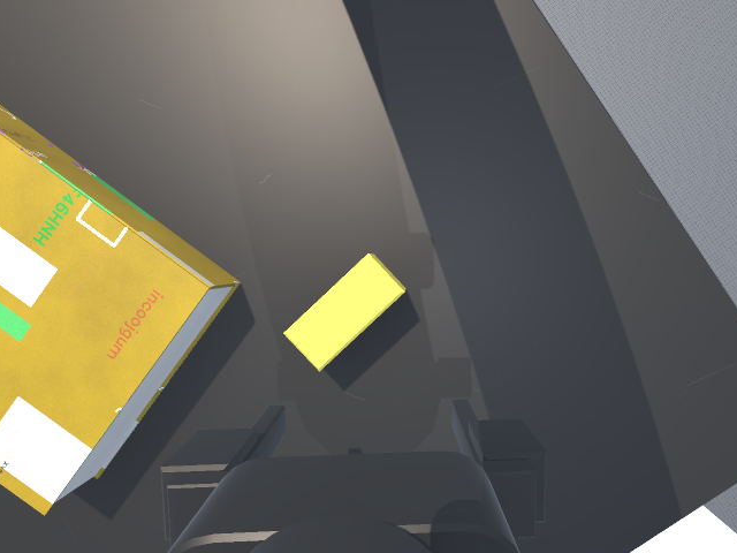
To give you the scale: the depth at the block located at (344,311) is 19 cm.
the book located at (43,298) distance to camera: 20 cm.
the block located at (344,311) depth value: 19 cm.
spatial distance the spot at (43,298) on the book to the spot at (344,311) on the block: 14 cm.
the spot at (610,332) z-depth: 20 cm.
